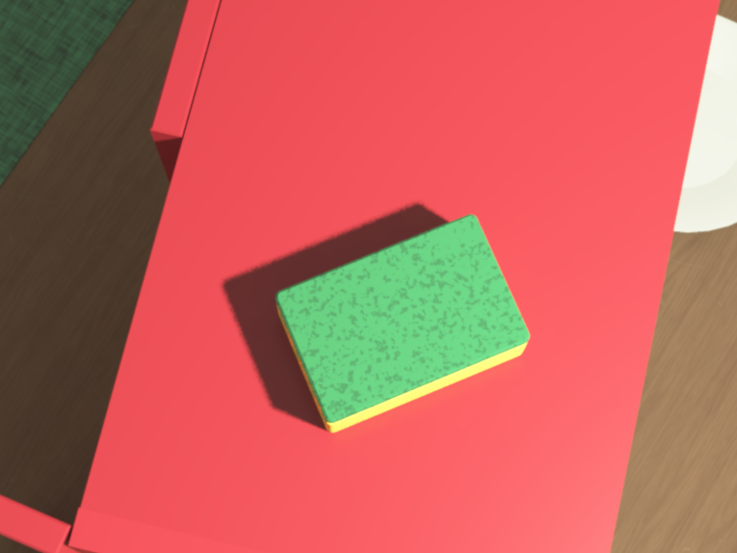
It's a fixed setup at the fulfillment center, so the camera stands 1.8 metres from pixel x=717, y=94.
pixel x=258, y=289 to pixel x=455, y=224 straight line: 0.115 metres
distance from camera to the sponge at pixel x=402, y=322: 0.844 metres
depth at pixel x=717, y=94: 1.8 metres
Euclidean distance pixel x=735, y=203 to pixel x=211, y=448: 1.023 metres
